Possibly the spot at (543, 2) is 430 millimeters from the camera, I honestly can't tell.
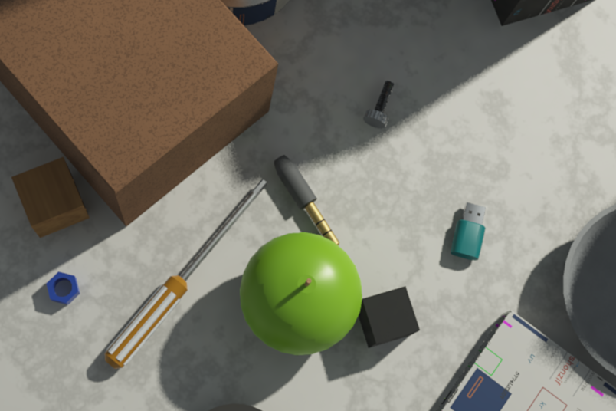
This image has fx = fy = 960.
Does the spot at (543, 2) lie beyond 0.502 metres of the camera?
Yes

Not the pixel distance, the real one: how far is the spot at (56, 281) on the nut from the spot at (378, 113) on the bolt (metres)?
About 0.211 metres

